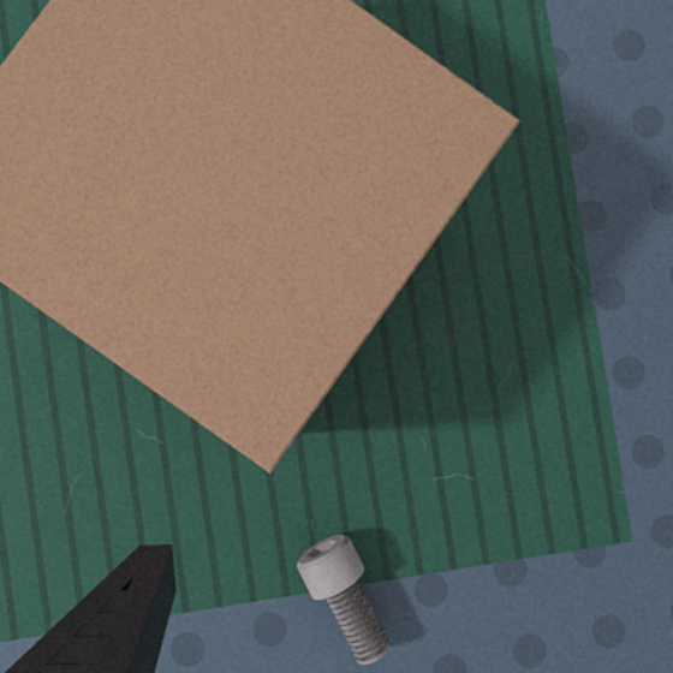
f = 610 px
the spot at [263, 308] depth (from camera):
179 mm.
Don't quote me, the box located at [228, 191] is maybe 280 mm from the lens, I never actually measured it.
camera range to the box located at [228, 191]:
180 mm.
